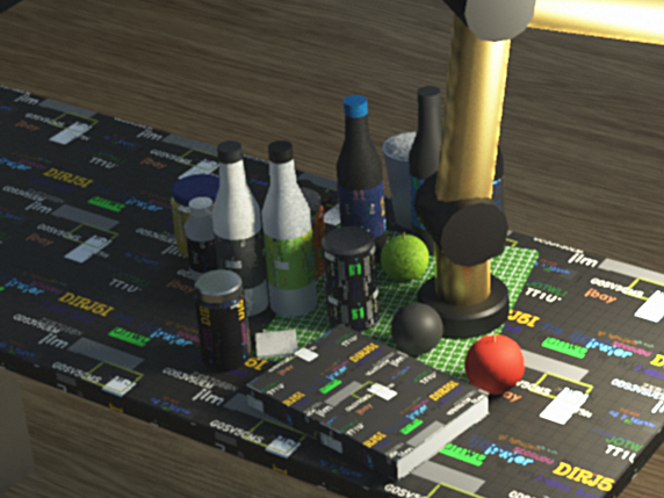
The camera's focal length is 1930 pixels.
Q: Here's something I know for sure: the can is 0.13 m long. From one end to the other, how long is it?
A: 0.13 m
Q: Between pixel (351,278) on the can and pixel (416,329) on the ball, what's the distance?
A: 0.11 m
